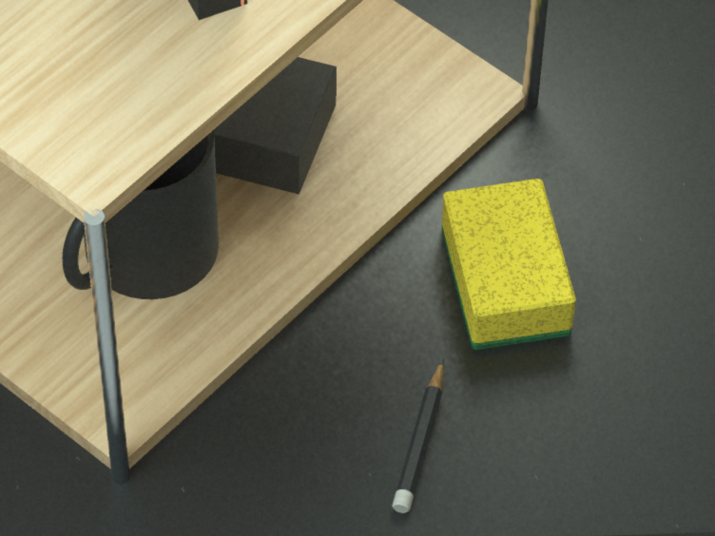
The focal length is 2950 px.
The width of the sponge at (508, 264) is 7 centimetres.
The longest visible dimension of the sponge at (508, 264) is 11 centimetres.
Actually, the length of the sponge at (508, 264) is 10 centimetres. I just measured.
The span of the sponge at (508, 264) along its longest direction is 10 centimetres.
